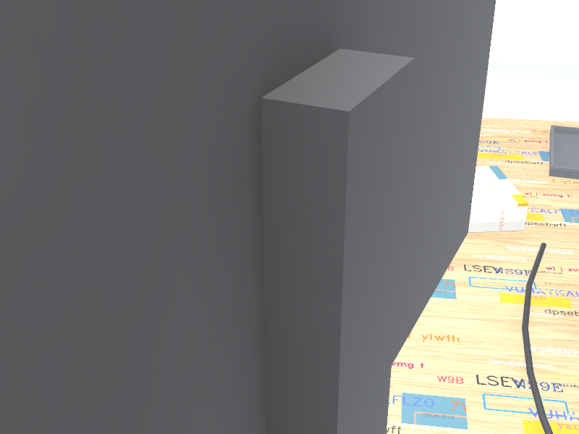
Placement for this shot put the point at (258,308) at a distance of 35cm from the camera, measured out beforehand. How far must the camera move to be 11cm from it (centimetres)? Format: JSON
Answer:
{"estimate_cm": 24}
